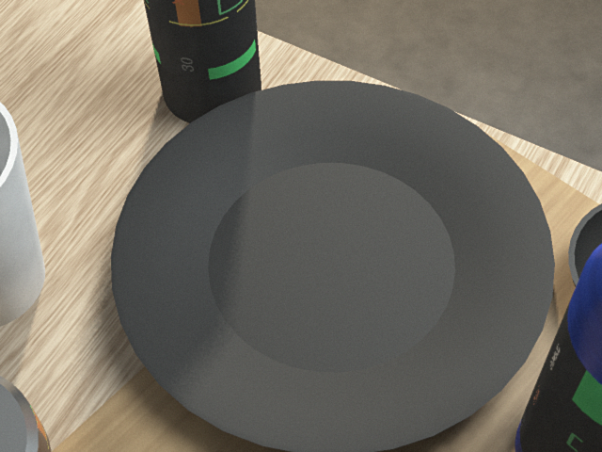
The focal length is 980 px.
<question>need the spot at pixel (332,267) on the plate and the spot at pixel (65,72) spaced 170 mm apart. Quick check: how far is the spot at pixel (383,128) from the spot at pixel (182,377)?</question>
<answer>Approx. 186 mm.</answer>
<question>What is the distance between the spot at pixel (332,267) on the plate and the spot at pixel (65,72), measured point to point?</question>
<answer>Approx. 219 mm.</answer>
